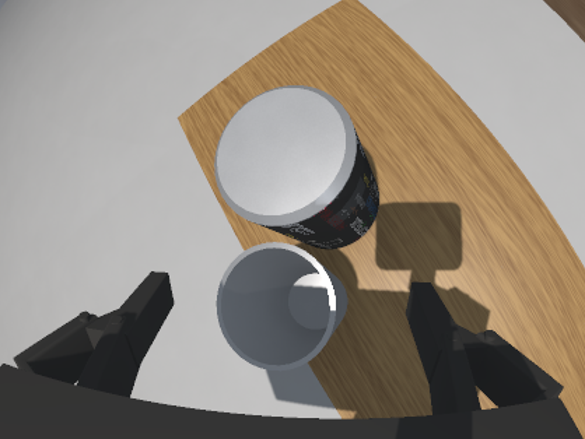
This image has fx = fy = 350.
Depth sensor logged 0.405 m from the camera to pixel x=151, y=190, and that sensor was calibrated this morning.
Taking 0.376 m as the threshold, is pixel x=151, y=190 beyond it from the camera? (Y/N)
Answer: Y
